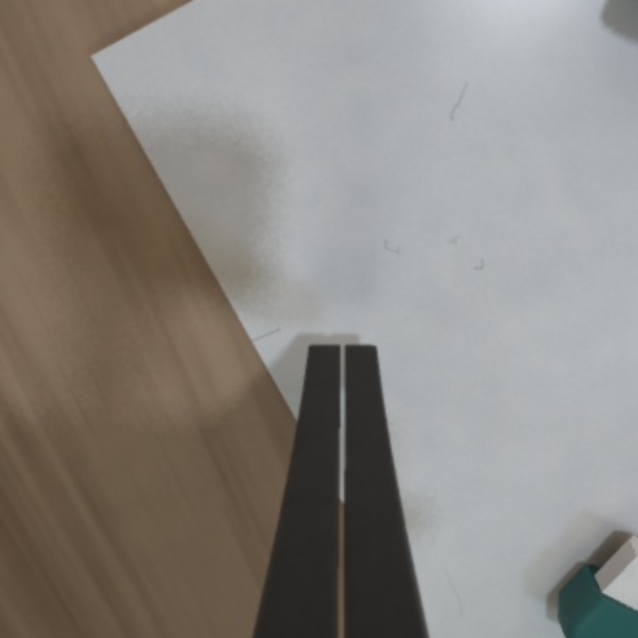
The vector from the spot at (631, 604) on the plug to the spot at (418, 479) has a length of 2.3 in.
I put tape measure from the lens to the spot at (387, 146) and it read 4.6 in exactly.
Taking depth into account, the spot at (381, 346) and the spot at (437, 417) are 0.9 in apart.
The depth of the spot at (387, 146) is 4.6 in.
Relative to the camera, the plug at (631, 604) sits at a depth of 5.7 in.
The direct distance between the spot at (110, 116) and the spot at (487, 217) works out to 3.2 in.
